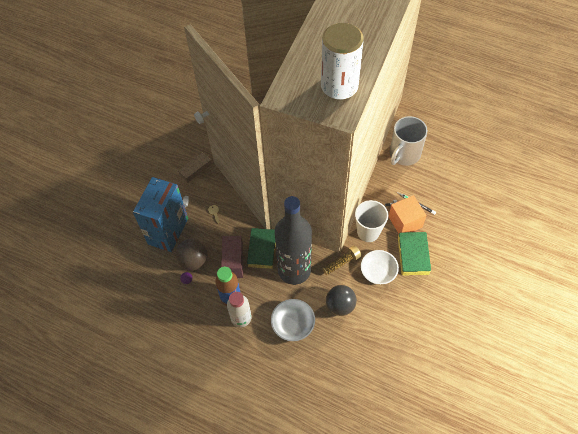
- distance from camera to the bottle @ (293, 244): 1.29 m
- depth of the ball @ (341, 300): 1.37 m
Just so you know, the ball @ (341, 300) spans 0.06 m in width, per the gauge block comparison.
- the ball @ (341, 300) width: 0.06 m
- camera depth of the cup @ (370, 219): 1.41 m
